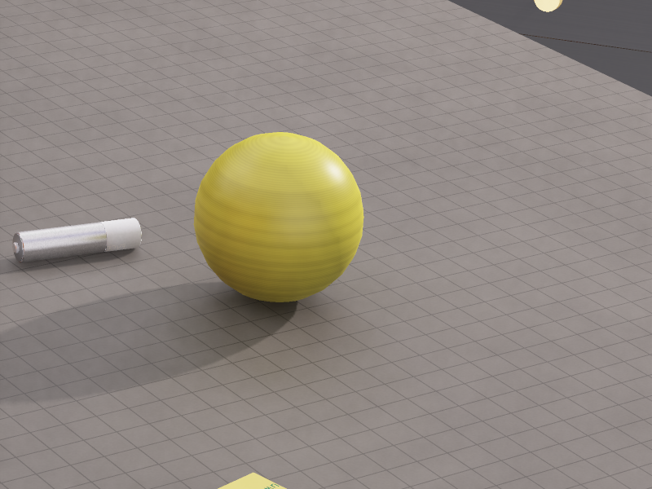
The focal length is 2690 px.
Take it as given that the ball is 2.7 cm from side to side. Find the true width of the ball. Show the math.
True size = 2.7 cm (given)
No estimate is needed, so the answer is 2.7 cm.
